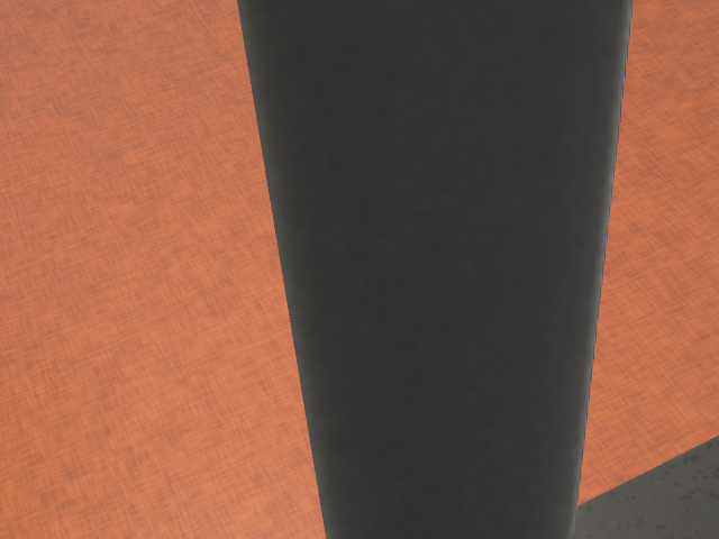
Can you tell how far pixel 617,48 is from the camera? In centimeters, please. 20.7
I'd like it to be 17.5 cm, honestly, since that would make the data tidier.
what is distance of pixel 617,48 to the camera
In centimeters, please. 20.7
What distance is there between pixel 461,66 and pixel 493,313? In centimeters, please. 6.5
